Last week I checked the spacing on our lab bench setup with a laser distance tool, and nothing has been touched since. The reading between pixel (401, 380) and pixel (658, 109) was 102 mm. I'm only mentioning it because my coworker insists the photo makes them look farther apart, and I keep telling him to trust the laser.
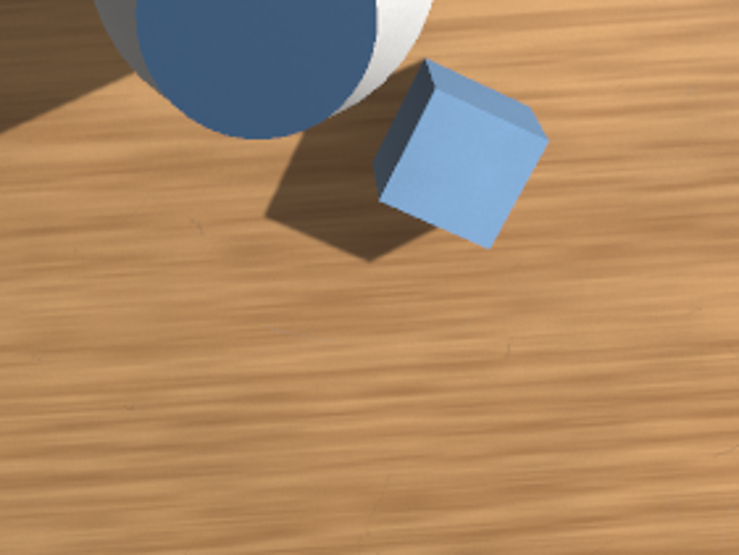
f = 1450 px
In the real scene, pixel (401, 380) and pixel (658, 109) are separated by 102 mm, point to point.
